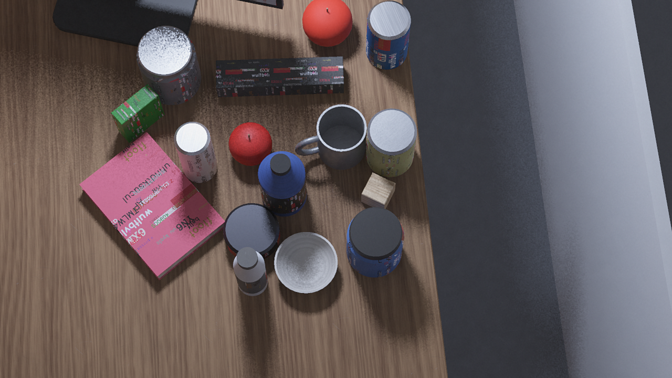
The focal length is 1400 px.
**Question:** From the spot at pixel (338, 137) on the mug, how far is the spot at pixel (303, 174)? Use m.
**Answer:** 0.15 m.

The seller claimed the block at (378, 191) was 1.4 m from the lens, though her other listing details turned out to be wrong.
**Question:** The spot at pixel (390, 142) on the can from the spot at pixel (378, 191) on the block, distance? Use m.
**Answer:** 0.09 m.

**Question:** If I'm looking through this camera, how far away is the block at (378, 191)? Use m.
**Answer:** 2.12 m.

